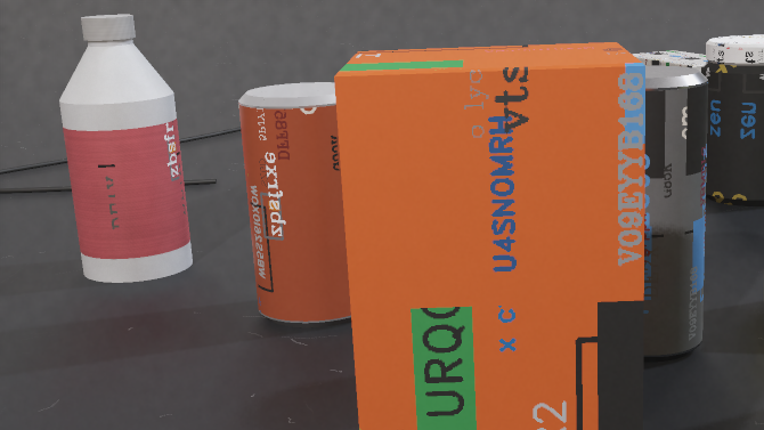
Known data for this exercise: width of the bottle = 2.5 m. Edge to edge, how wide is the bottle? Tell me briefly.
2.5 m can't be right. It looks like about 0.066 m.
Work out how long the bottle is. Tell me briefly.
It comes to about 0.159 m.
